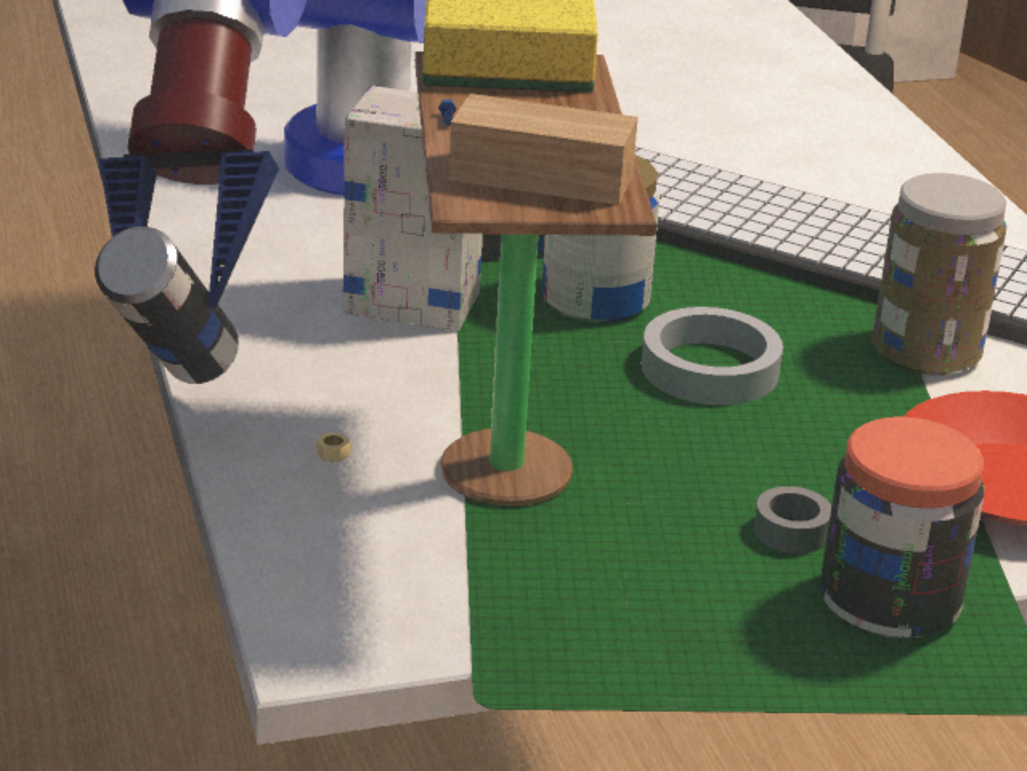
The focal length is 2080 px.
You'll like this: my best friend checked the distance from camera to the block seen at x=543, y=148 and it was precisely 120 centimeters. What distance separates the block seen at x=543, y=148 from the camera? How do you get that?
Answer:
Distance from the camera = 120.0 cm (from the question)
So the depth is 120.0 cm.
